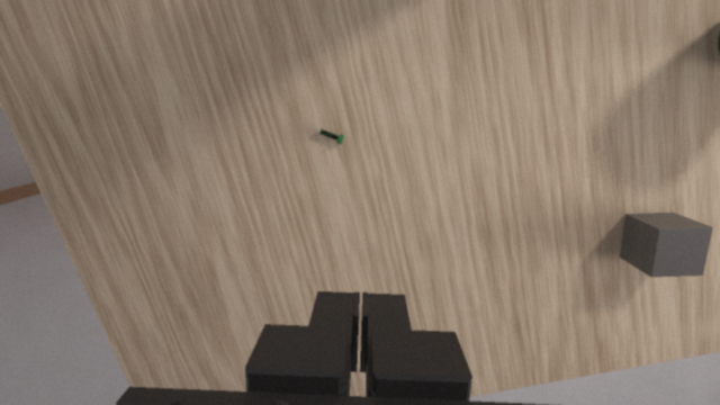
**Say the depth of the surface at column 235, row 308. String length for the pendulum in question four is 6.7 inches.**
16.5 inches

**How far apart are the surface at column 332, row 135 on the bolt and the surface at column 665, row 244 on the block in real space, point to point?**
12.3 inches

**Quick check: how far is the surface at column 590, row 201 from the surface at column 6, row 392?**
74.8 inches

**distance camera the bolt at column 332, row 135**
14.2 inches

